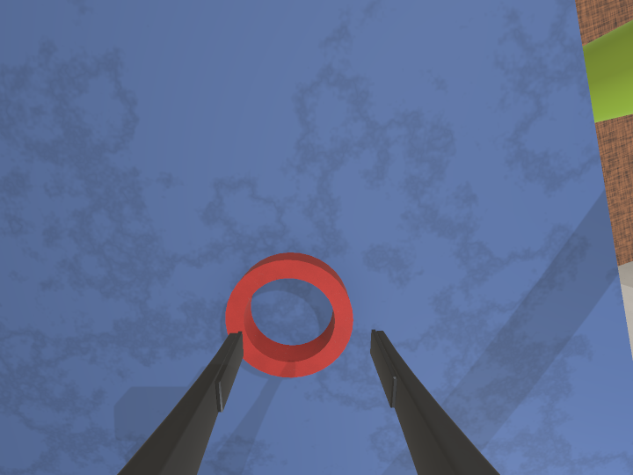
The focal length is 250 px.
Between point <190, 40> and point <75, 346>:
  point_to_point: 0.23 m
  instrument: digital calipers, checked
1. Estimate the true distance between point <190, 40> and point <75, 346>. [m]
0.23 m
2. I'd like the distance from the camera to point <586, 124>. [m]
roughly 0.165 m
